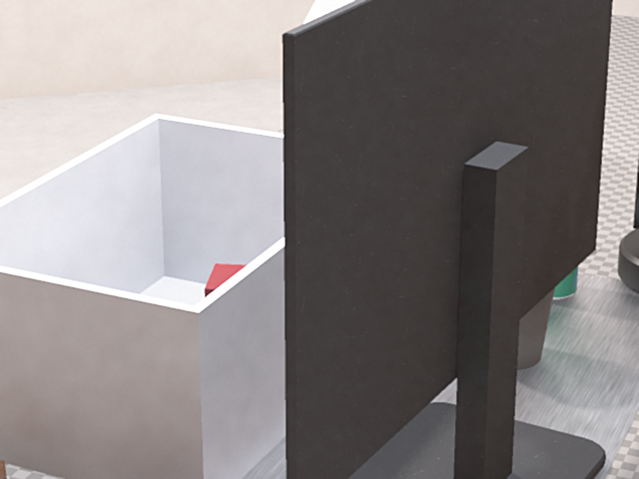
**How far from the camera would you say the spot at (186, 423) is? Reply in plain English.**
Along the camera's viewing axis, the spot at (186, 423) is 1.27 m out.

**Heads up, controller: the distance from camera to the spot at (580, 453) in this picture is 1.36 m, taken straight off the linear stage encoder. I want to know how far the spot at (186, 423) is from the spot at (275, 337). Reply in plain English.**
The spot at (186, 423) and the spot at (275, 337) are 0.12 m apart.

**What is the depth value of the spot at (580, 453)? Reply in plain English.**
In camera coordinates, the spot at (580, 453) has a depth of 1.36 m.

